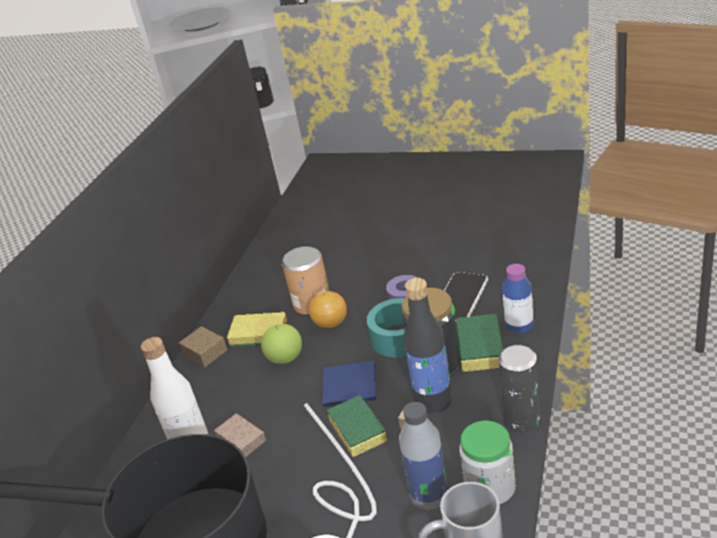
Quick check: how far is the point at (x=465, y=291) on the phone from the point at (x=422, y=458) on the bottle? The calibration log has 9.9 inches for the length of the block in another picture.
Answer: Around 19.5 inches, point to point.
